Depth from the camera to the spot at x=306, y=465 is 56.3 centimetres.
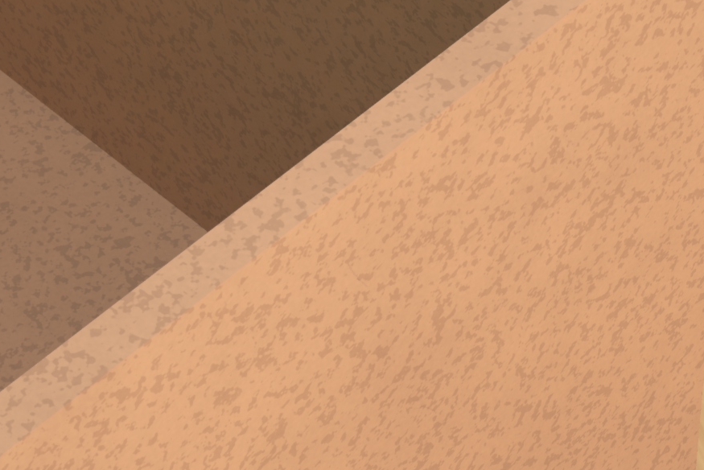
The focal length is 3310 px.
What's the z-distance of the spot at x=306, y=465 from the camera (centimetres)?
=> 56.3
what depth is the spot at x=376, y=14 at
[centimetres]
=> 66.4
